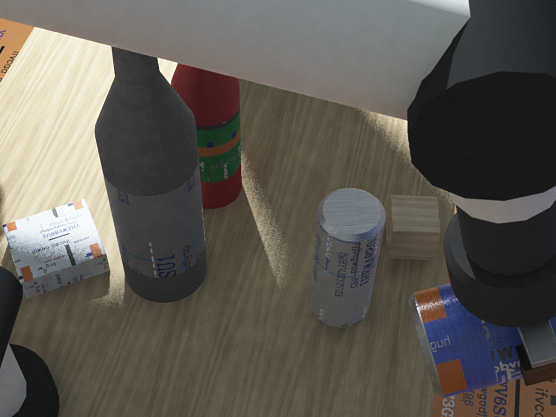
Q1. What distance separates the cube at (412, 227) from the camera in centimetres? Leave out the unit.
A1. 76.6

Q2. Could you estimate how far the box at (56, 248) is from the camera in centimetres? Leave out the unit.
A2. 76.4

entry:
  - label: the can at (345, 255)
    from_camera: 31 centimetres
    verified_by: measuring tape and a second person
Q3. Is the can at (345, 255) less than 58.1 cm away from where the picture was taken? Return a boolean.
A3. true

